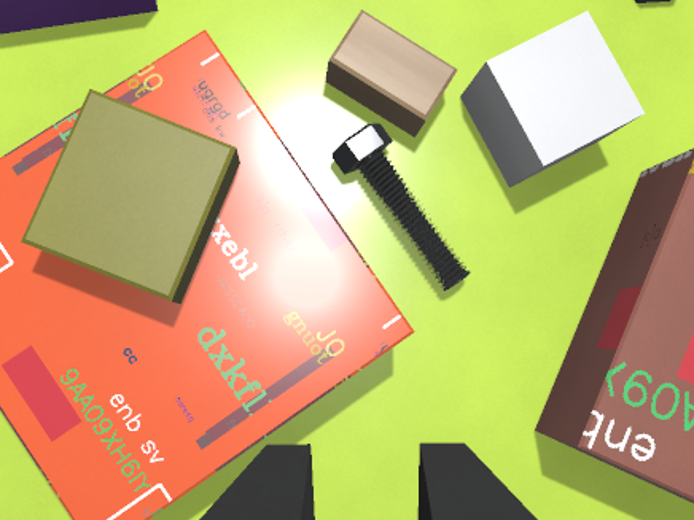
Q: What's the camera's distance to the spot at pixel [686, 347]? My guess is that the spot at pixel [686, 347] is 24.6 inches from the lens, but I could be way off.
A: roughly 8.2 inches
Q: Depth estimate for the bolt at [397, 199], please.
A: roughly 9.1 inches
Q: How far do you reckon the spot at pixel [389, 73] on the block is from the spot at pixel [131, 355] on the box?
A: roughly 4.1 inches
